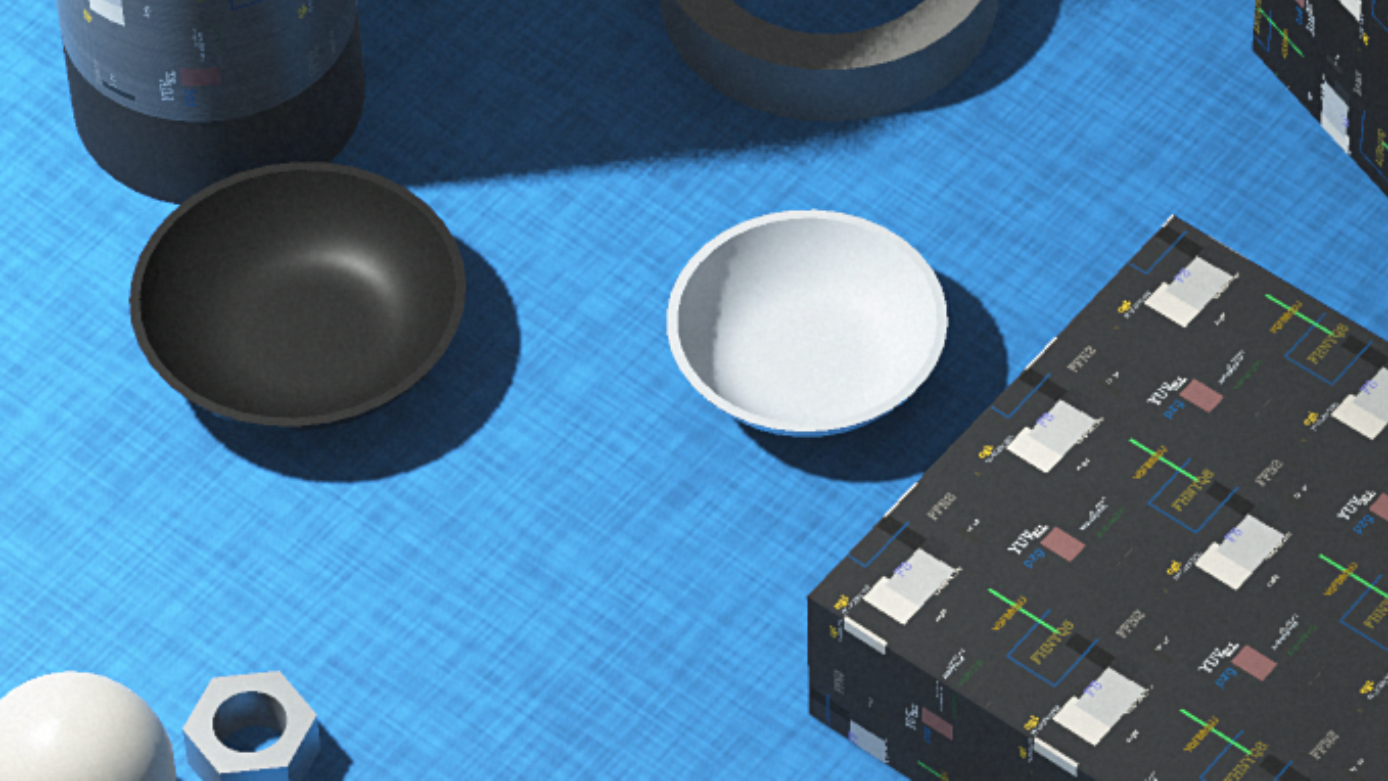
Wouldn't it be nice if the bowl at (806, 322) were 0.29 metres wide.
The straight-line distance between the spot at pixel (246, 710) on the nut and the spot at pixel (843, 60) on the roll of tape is 0.28 metres.
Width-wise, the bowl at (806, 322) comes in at 0.08 metres.
